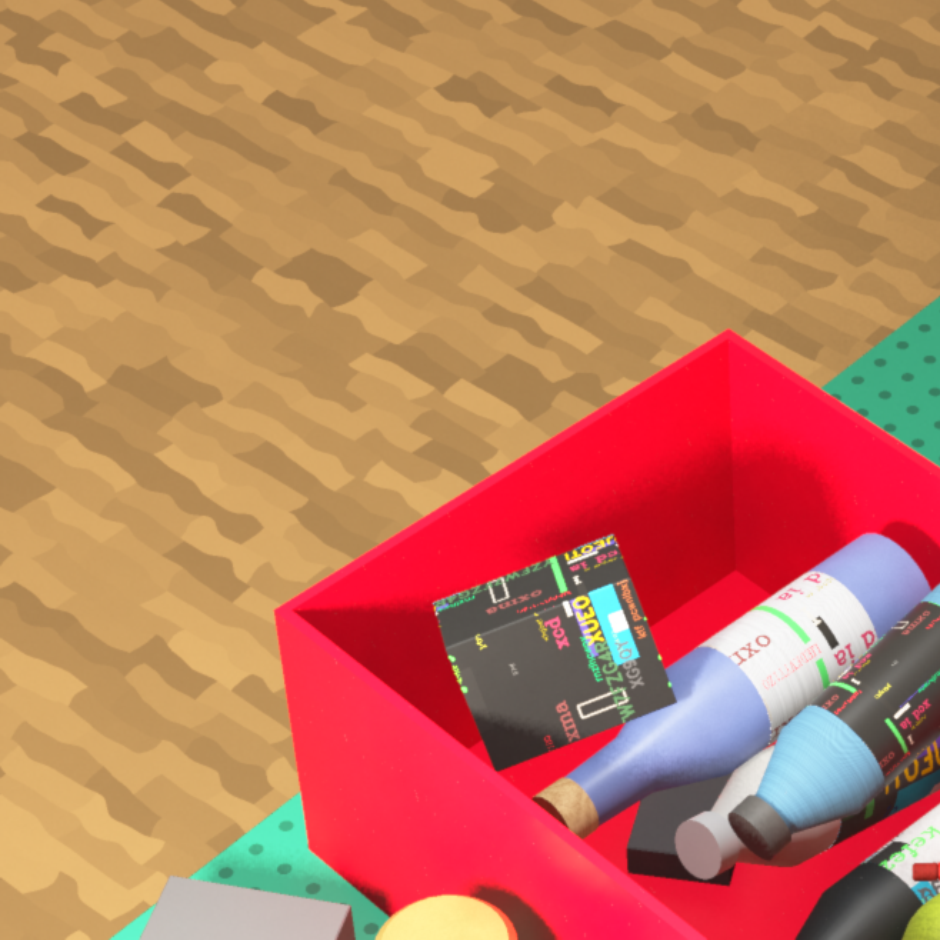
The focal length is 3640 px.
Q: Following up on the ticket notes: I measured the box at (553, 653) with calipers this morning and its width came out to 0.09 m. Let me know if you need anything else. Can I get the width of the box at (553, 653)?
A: 0.09 m
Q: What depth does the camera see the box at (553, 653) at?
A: 1.69 m from the camera.
